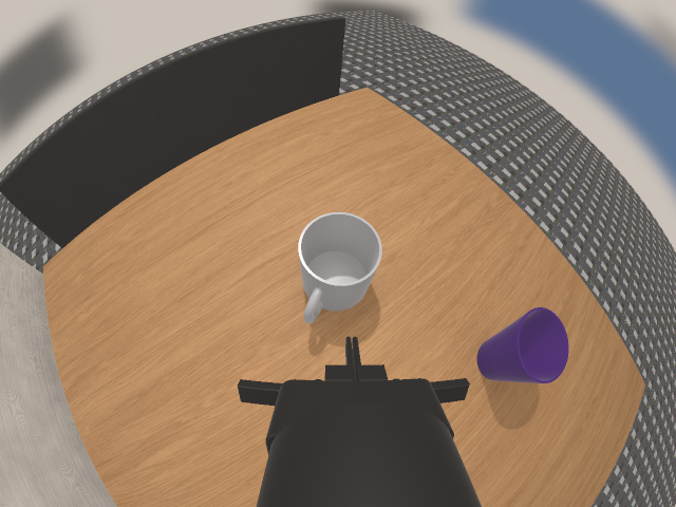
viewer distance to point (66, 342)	28.6 cm.
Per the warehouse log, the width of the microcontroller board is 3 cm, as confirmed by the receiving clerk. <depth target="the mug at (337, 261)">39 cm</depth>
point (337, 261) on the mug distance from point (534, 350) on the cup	31.1 cm.
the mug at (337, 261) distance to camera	39 cm.
